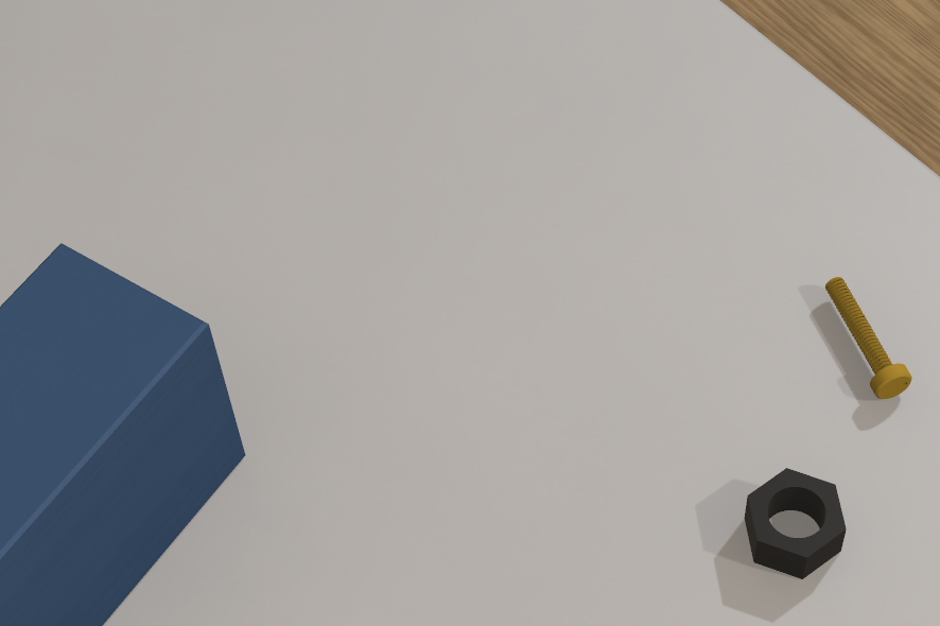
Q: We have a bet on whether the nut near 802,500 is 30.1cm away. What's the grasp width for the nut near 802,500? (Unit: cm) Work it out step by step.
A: Depth: about 35.1 cm
Edge pixels: (746, 507), (842, 539)
Size in pixels = sqrt((842 - 746)^2 + (539 - 507)^2) = 101 px
Focal length: about 1980 px
Real size = depth * size in pixels / focal length = 35.1 * 101 / 1980 = 1.8 cm
